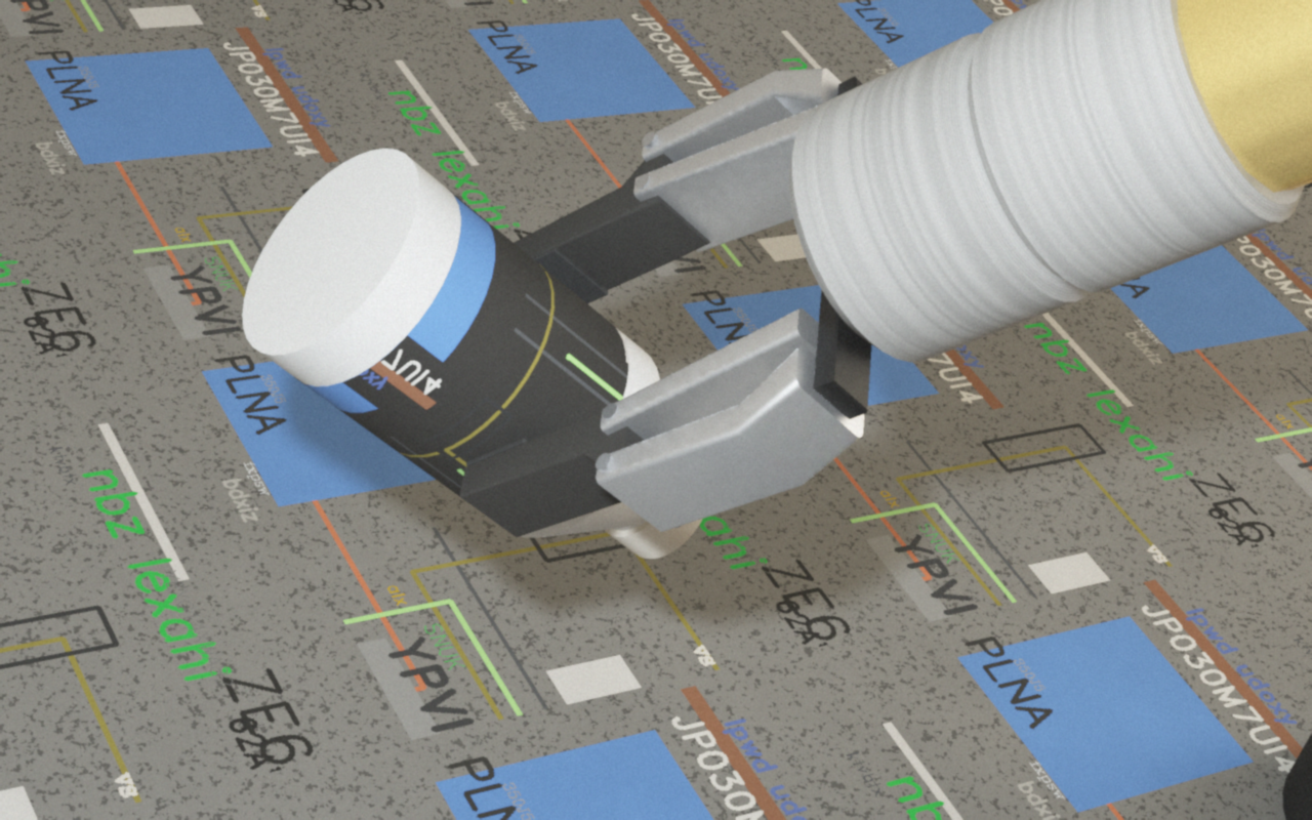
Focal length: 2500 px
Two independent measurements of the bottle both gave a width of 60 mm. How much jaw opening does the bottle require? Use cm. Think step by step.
Physical span: about 6.0 cm (from the question)
Answer: 6.0 cm
